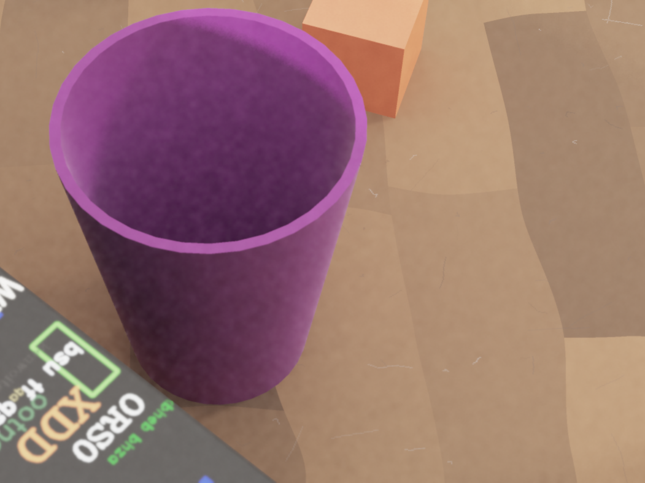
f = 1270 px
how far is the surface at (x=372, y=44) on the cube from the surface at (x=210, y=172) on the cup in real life 84 mm
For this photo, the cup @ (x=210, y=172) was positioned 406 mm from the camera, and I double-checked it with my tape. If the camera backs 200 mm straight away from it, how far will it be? 606 mm
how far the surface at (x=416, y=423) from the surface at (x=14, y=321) 212 mm
